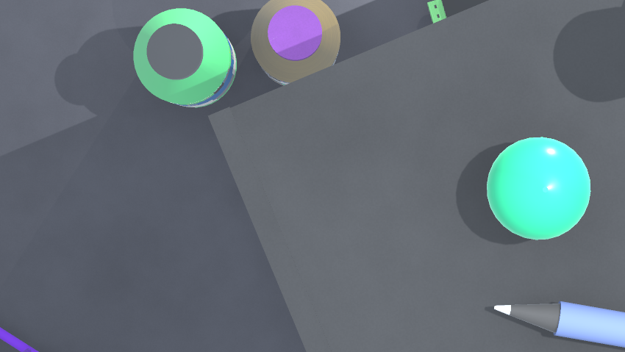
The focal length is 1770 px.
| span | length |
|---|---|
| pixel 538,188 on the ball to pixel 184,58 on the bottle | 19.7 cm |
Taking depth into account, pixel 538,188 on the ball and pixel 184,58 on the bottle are 19.7 cm apart.
